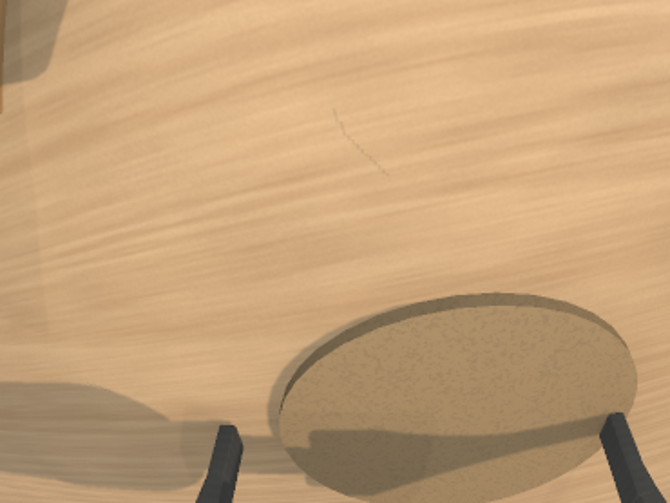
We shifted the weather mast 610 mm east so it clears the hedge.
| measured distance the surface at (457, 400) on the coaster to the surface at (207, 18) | 101 mm |
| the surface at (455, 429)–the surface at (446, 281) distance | 51 mm |
